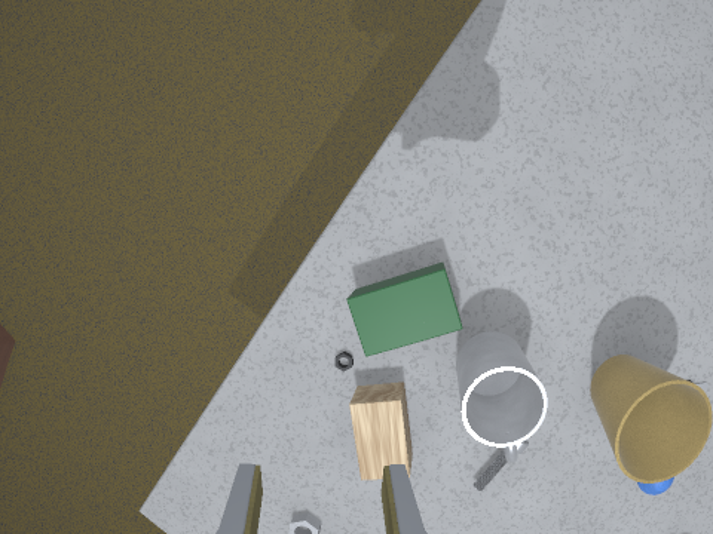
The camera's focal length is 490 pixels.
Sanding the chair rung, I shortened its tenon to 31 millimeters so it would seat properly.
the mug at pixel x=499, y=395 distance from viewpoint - 438 millimeters
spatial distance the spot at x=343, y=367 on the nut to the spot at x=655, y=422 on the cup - 306 millimeters
